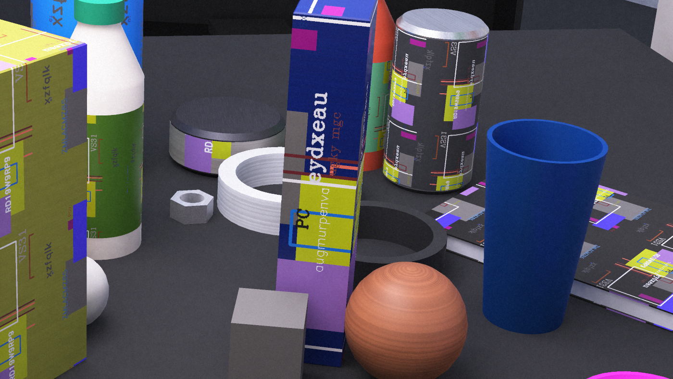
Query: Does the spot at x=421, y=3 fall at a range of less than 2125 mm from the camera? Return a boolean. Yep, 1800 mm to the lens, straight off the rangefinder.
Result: true
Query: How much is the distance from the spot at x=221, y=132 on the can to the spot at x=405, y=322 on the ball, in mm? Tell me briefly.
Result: 237 mm
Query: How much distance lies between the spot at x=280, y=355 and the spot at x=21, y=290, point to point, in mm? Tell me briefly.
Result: Straight line: 102 mm.
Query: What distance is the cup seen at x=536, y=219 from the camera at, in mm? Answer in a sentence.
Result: That's 592 mm.
